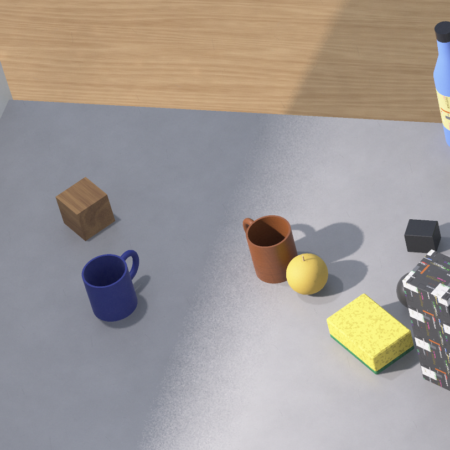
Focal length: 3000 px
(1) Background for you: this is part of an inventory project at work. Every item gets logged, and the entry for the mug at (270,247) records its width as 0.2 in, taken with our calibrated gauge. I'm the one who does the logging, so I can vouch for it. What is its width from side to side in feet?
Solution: 0.2 in can't be right. It looks like about 0.2 feet.
